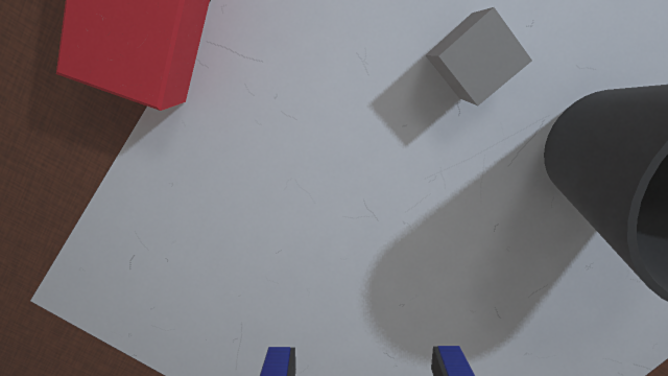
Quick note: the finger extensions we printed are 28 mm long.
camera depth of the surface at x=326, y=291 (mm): 239
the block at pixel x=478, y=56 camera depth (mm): 168
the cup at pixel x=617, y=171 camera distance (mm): 141
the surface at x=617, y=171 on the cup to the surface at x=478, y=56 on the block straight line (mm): 69
